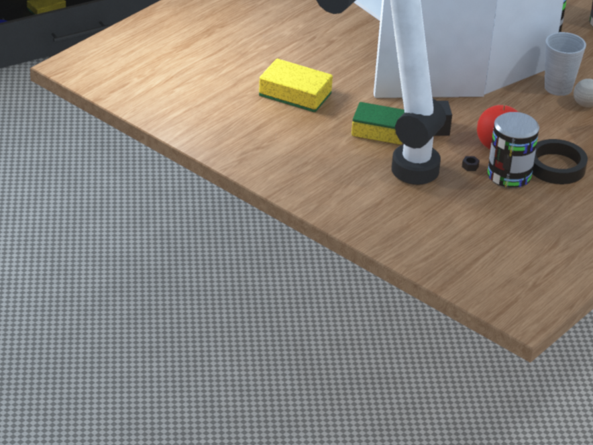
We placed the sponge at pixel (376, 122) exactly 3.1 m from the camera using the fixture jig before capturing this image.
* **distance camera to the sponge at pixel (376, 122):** 3.1 m
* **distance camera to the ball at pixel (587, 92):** 3.2 m
